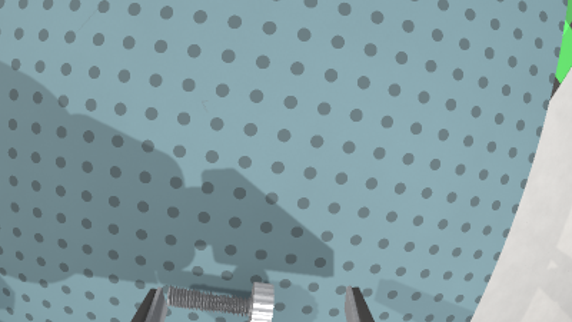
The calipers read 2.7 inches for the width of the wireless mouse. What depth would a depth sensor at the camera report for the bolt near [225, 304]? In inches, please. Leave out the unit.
5.1
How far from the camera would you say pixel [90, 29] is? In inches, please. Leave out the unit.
4.5
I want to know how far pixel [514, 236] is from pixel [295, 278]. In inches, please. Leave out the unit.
47.8
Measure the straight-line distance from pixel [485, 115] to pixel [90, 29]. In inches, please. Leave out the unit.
5.6
